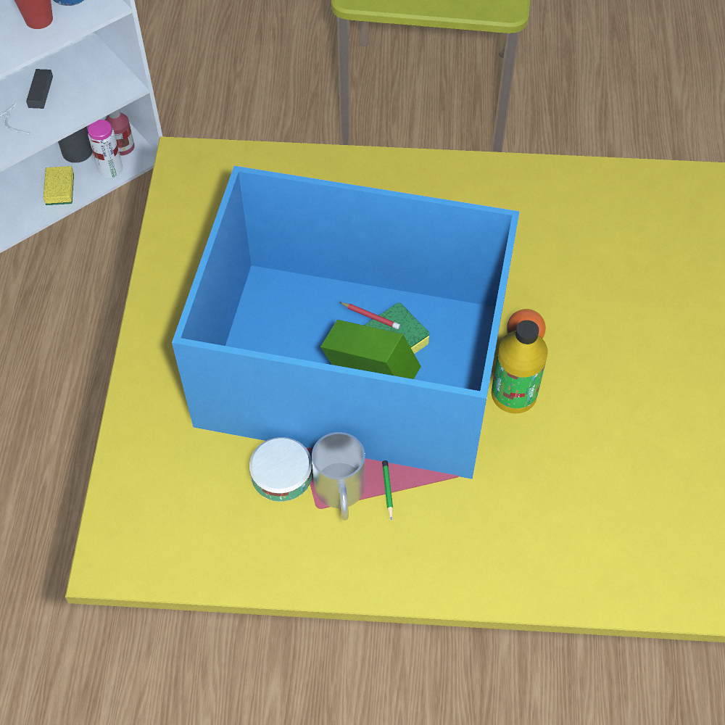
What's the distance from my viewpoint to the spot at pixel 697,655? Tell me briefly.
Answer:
7.6 feet or so.
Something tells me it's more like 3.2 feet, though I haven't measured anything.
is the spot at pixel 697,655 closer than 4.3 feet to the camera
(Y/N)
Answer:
N
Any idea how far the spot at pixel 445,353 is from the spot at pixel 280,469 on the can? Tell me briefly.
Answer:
I get 1 foot.
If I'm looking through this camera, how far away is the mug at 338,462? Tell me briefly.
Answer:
5.4 feet or so.
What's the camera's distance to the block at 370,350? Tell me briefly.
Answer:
Somewhere near 5.2 feet.
